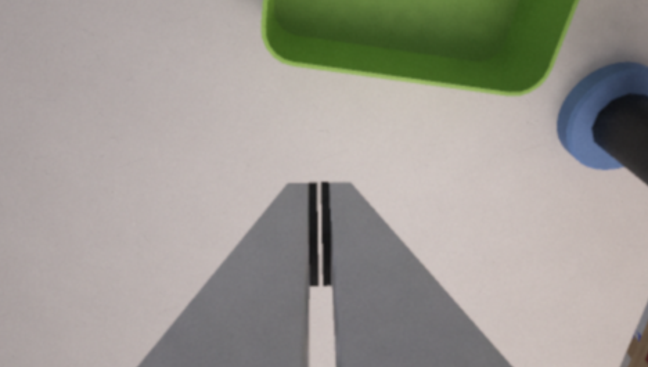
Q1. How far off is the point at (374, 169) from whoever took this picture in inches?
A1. 15.9

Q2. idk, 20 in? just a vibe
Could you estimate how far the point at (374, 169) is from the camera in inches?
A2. 15.9

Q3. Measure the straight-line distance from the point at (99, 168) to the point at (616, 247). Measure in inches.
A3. 19.6

